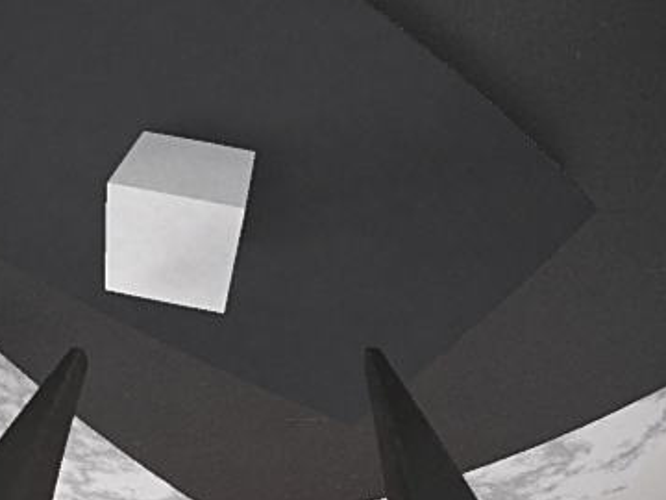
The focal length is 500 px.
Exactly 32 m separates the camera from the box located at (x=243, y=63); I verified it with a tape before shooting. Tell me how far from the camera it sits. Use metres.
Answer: 32 m can't be right. It looks like about 0.142 m.
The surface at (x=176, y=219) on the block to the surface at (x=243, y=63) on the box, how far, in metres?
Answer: 0.052 m
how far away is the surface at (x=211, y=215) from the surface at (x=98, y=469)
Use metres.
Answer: 0.303 m
